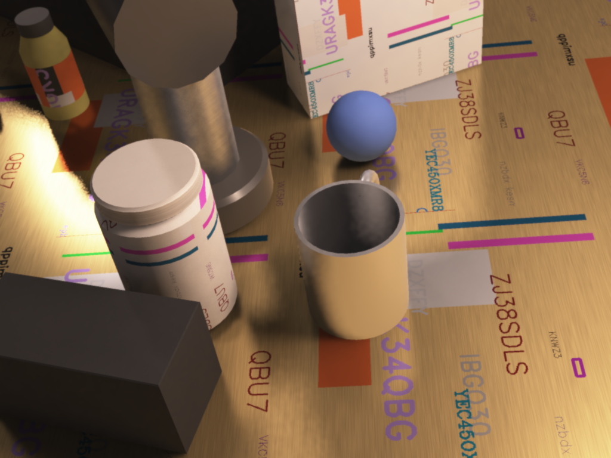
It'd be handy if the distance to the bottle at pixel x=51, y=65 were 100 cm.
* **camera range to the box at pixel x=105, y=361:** 47.8 cm
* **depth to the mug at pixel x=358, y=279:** 51.7 cm
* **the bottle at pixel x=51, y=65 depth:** 74.1 cm
